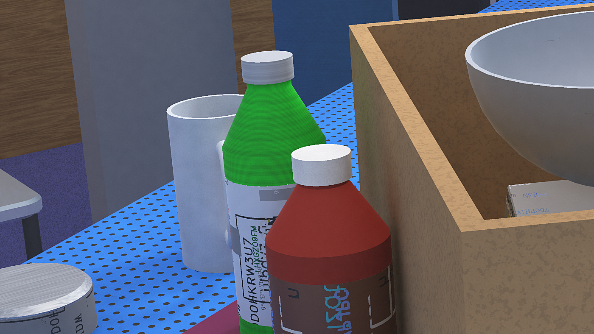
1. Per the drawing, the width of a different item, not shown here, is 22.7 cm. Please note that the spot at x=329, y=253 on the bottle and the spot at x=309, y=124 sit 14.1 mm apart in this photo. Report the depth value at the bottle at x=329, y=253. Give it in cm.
approx. 69.8 cm
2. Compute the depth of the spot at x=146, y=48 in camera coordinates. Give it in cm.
approx. 310.3 cm
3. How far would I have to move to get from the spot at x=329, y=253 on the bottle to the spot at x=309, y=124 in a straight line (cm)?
That 14.1 mm doesn't fit this picture. I'd estimate 14.1 cm.
